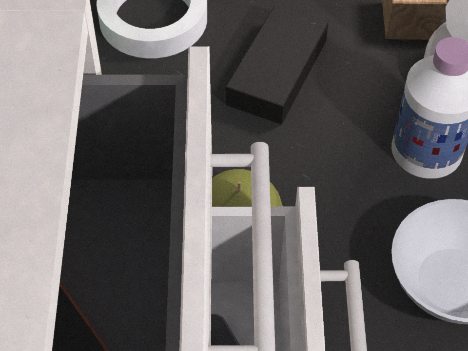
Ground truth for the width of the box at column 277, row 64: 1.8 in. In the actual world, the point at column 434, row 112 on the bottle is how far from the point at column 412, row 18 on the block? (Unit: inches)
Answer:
Approximately 5.2 in.
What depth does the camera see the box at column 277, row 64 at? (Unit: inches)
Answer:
Approximately 26.2 in.
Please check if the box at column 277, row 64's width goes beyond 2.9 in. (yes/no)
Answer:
No.
